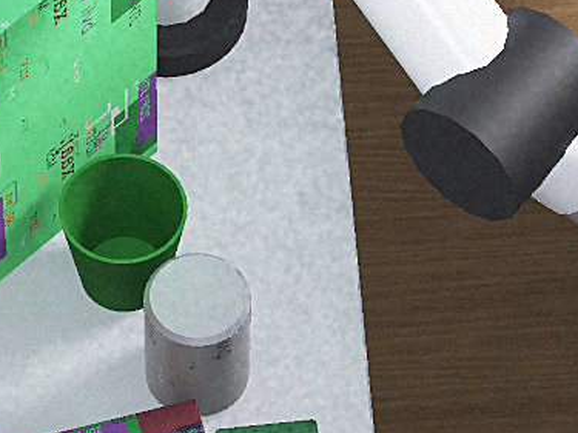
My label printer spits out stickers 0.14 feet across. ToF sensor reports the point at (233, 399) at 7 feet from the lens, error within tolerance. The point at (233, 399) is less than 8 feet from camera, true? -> Yes
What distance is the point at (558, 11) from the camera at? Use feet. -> Roughly 10 feet
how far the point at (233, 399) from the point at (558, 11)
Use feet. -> Roughly 3 feet
